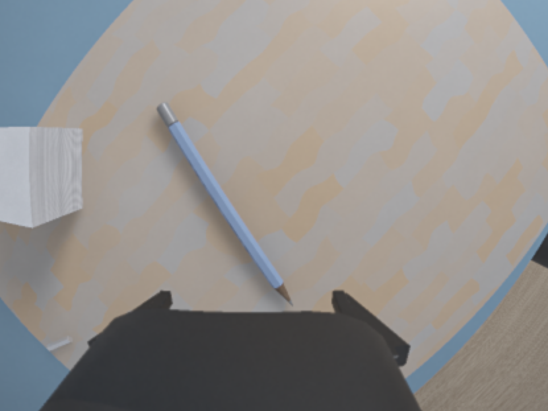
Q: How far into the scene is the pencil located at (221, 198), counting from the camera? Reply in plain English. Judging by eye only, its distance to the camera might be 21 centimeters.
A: Looks like 16.9 centimeters.
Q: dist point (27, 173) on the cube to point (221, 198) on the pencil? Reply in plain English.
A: approx 10.6 centimeters
